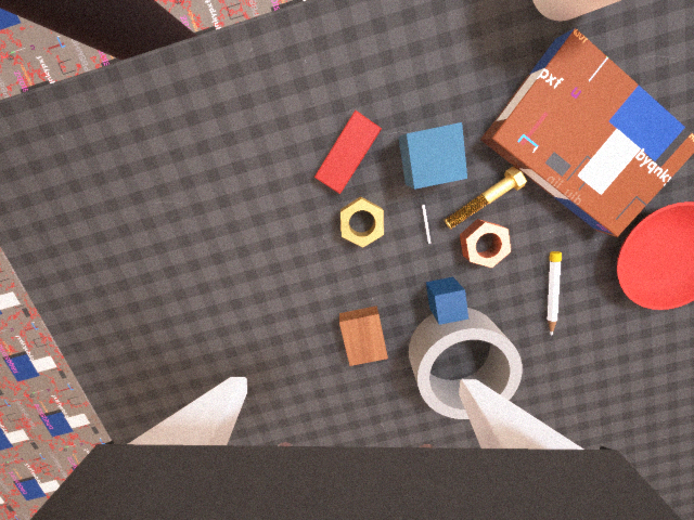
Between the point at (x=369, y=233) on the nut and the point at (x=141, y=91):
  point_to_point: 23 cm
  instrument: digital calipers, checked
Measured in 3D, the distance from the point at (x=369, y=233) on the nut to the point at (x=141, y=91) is 23 cm.
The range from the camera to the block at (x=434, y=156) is 28 cm.
